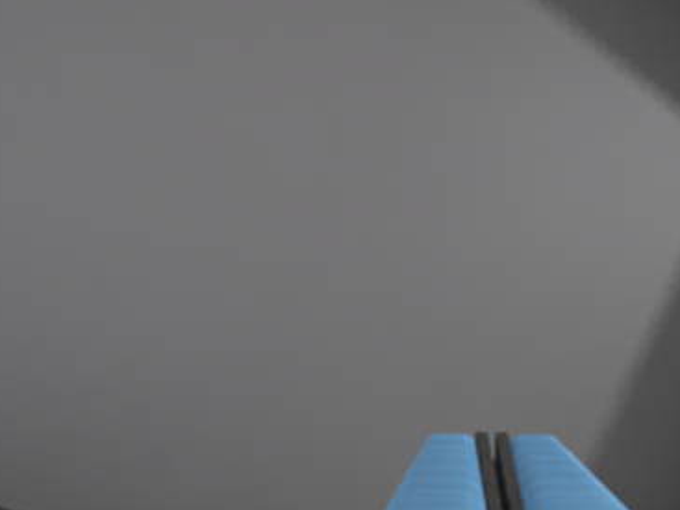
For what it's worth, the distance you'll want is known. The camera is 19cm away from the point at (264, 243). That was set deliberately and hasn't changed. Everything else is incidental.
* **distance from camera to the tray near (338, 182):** 19.4cm
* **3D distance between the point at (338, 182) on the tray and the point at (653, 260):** 8cm
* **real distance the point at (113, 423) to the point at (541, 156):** 10cm
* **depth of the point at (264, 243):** 19cm
